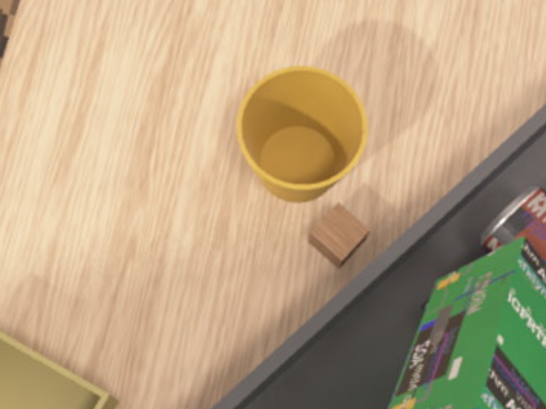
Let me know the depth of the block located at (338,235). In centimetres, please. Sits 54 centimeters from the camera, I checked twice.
54 centimeters
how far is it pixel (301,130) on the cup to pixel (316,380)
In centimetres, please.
13.7 centimeters
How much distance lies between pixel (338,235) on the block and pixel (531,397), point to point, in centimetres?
20 centimeters
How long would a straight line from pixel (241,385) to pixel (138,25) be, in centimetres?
22.6 centimeters
